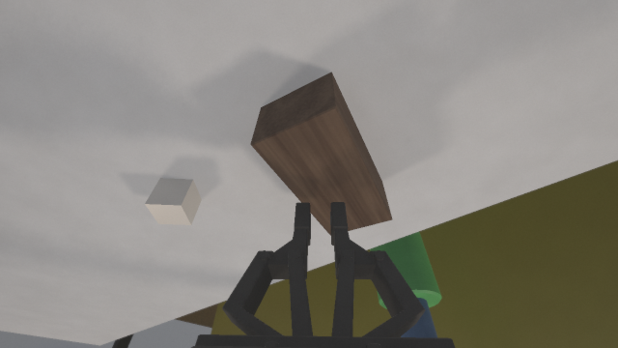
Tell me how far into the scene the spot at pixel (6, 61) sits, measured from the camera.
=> 5.6 inches.
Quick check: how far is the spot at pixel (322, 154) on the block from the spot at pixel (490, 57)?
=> 4.2 inches.
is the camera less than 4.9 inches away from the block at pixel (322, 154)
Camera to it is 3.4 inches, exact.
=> Yes.
